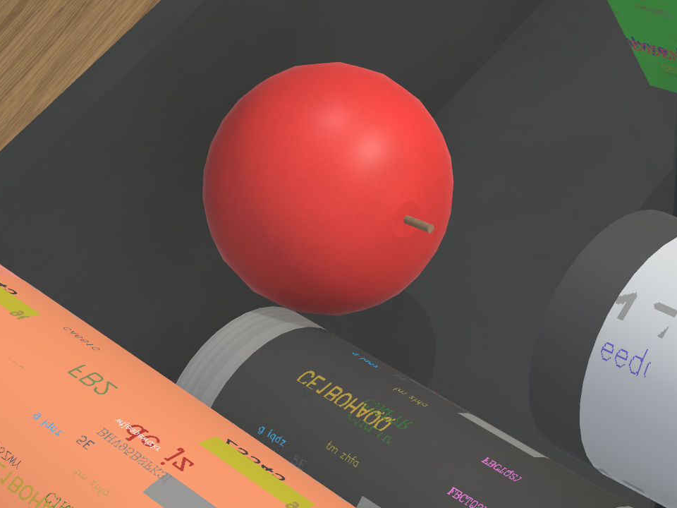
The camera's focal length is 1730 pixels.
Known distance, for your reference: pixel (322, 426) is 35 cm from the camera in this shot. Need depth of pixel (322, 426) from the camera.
35 cm
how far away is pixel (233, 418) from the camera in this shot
36 cm
